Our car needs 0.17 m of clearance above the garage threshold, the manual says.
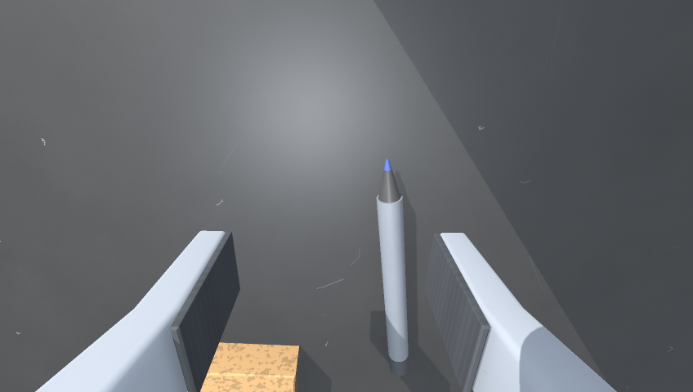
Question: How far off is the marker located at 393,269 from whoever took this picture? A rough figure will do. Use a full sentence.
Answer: The camera sees the marker located at 393,269 at a depth of 0.16 m.

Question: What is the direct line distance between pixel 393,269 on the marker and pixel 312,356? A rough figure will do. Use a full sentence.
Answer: Taking depth into account, pixel 393,269 on the marker and pixel 312,356 are 0.09 m apart.

